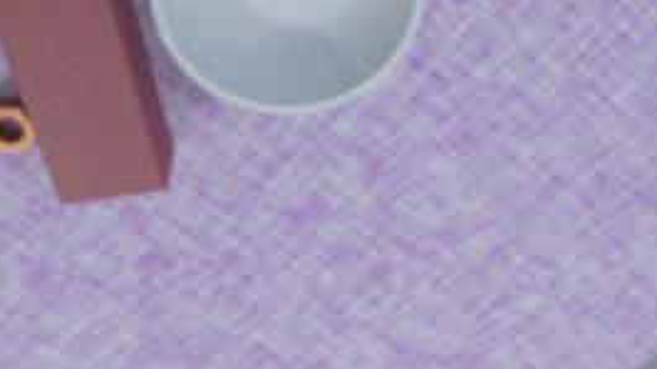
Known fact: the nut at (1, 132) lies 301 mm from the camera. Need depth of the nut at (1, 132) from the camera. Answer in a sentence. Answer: The nut at (1, 132) sits 301 mm from the camera.
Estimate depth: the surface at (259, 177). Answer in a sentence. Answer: The depth of the surface at (259, 177) is 320 mm.
